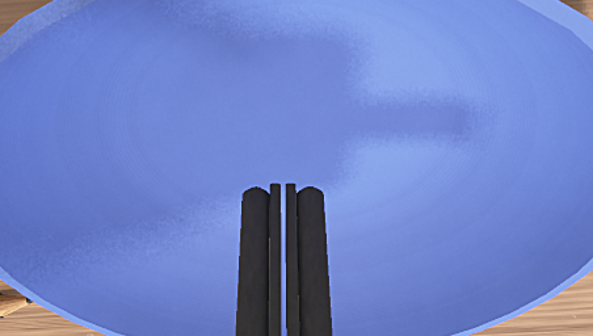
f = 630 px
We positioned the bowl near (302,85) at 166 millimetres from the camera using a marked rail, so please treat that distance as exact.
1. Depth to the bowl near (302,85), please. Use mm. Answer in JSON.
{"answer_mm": 166}
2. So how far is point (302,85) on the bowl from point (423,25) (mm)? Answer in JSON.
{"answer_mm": 36}
